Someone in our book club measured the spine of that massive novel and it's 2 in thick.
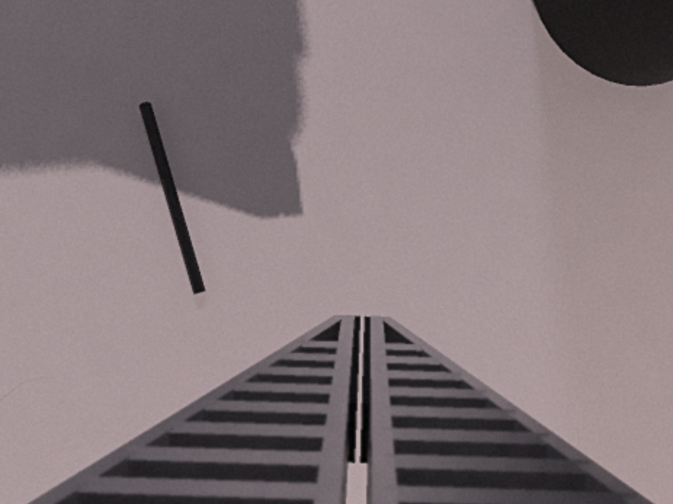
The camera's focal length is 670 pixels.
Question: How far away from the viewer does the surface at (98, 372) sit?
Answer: 7 in.

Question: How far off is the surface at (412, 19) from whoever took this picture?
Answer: 7 in.

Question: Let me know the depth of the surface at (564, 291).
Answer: 7 in.

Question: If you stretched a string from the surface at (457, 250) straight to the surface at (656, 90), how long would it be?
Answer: 3 in.

